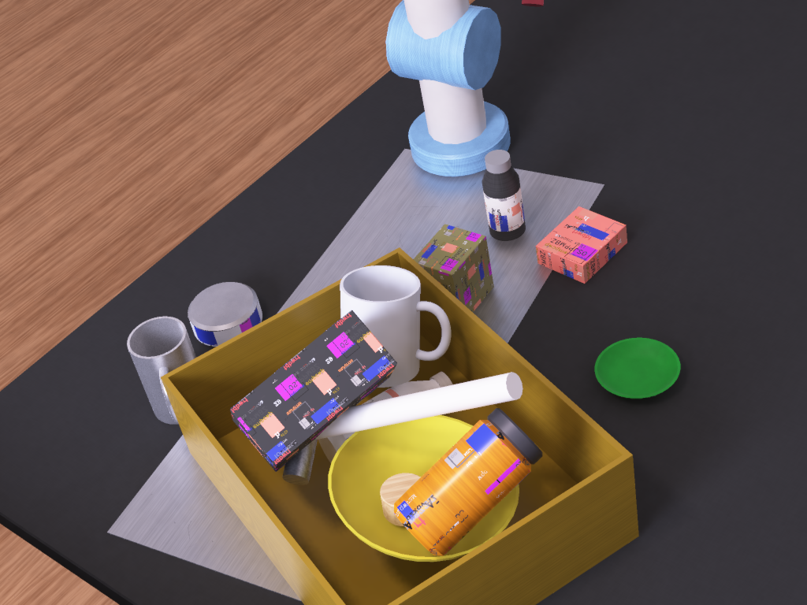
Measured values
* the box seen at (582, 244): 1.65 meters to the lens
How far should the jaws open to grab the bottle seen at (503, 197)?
approx. 0.04 meters
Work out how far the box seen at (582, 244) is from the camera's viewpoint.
1.65 meters
